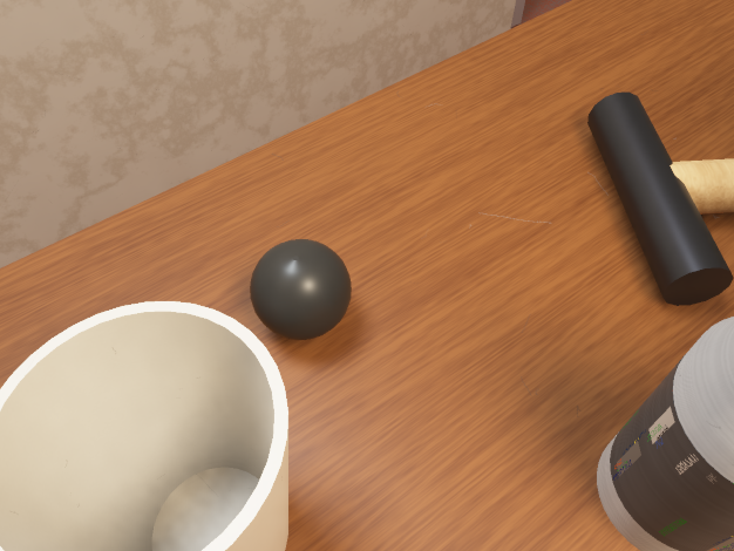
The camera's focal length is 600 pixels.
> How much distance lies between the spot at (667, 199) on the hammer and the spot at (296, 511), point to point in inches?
approximately 7.7 inches
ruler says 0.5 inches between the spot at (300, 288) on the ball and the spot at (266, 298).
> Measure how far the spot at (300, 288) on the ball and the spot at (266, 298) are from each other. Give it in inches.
0.5 inches
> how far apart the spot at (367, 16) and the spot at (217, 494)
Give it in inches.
approximately 21 inches
